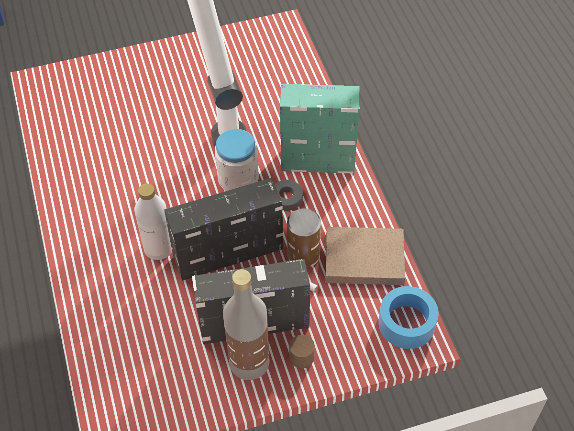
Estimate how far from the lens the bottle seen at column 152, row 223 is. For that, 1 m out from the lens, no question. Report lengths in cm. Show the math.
Distance = 100.0 cm (your figure)
So the depth is 100.0 cm.
